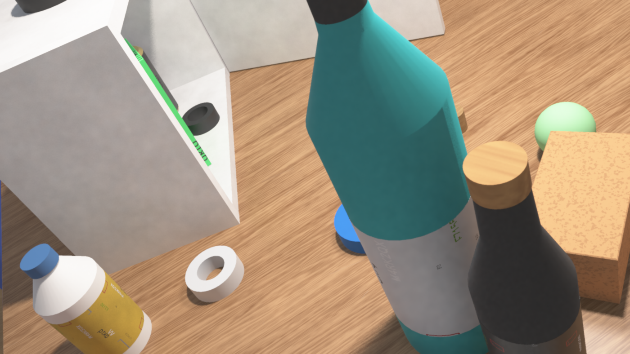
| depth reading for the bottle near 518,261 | 0.3 m |
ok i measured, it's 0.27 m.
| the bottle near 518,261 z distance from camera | 0.27 m |
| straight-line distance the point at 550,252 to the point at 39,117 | 0.42 m |
